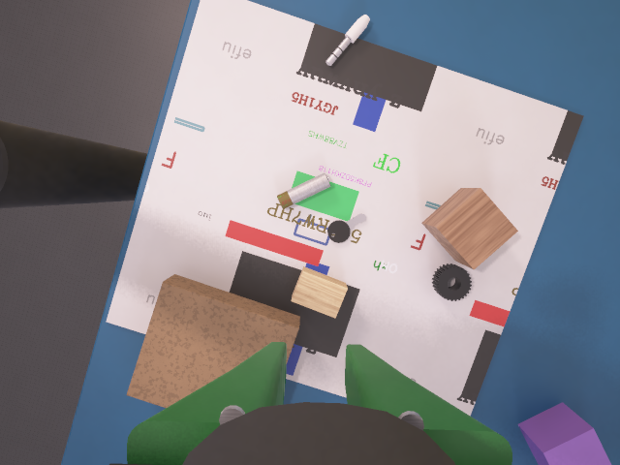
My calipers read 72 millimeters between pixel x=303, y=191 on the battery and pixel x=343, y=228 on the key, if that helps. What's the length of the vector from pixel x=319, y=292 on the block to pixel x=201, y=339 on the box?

155 millimeters

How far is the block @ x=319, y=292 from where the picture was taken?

564 millimeters

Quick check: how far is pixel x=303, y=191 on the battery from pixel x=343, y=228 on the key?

72 millimeters

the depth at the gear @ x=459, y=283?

581 millimeters

